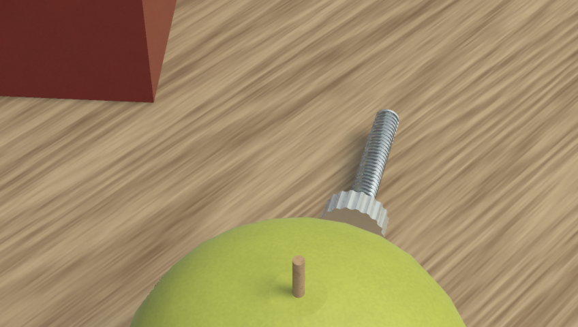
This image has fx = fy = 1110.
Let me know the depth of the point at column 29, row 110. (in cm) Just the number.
37.4
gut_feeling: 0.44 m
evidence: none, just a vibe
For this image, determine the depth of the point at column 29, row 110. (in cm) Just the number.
37.4
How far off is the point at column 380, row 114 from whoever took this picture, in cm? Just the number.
35.4
